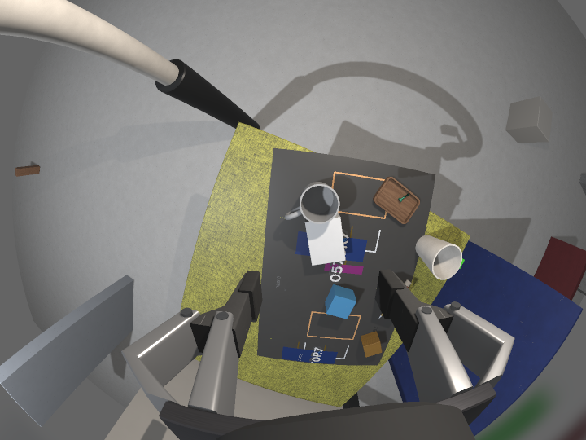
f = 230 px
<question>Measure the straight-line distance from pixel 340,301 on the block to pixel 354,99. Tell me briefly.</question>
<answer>Straight line: 1137 mm.</answer>
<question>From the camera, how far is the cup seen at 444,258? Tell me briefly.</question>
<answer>422 mm or so.</answer>
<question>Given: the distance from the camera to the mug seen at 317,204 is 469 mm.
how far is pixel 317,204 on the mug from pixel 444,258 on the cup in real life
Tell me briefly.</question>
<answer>312 mm</answer>
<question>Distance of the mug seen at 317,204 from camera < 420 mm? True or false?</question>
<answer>false</answer>
